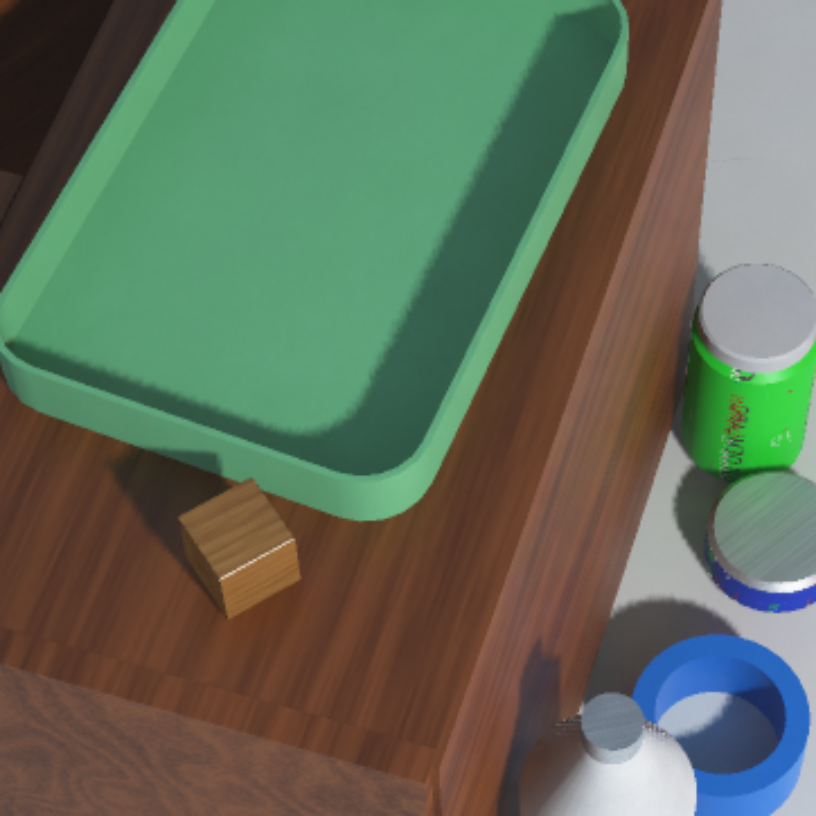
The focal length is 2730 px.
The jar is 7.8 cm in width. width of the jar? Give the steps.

True size = 7.8 cm, as given
So the width is 7.8 cm.
